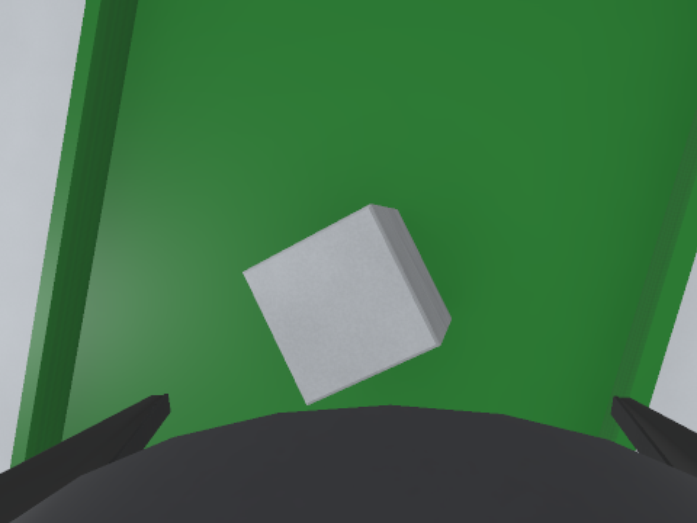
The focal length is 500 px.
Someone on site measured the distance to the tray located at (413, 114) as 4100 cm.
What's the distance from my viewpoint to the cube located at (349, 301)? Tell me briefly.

The camera is 13 cm from the cube located at (349, 301).

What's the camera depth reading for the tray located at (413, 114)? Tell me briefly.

It looks closer to 16.2 cm, so I'd double-check that 4100 cm.

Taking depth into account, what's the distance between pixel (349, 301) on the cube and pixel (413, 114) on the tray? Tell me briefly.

Straight line: 6.9 cm.

